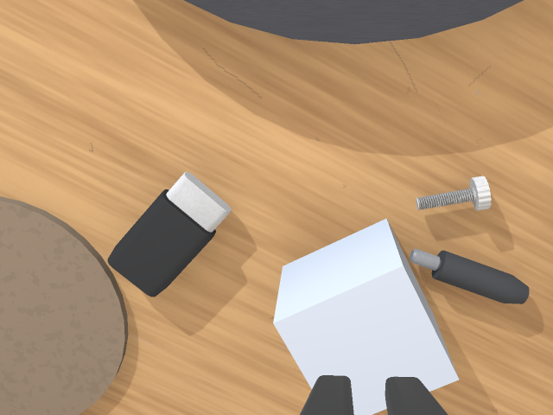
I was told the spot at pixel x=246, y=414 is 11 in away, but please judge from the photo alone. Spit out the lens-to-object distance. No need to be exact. 9 in
